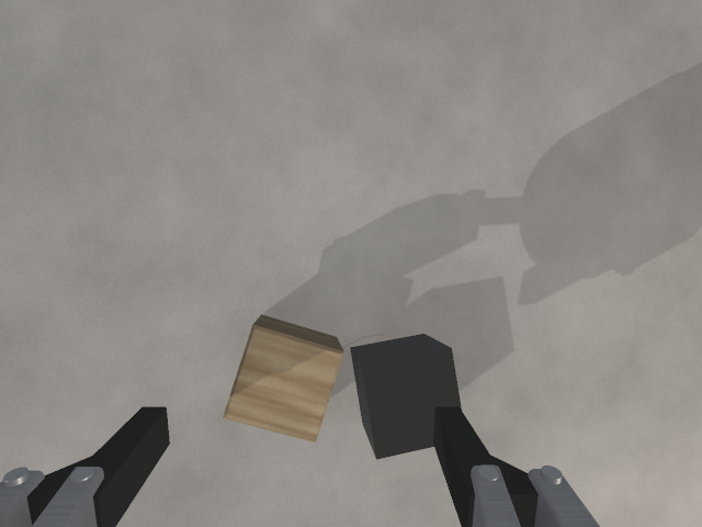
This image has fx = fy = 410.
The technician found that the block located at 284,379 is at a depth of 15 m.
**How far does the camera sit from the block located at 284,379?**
It looks closer to 14.6 cm, so I'd double-check that 15 m.

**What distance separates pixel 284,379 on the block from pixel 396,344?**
Approx. 5.2 cm.

